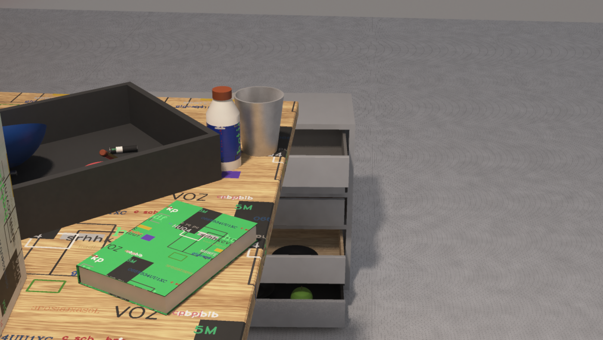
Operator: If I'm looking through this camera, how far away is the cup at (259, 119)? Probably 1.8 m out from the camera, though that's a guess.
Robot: Approximately 1.281 m.
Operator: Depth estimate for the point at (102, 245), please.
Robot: Approximately 1.059 m.
